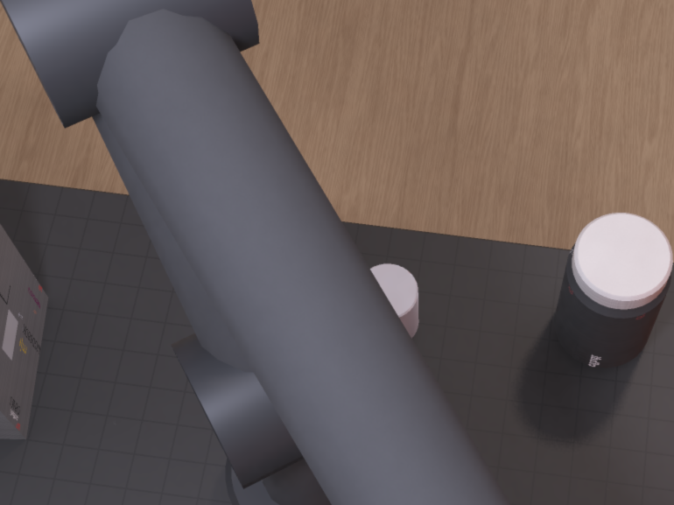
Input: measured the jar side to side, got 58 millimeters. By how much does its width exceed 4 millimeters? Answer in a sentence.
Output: It works out to 54 millimeters.
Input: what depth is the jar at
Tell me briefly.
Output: 706 millimeters.
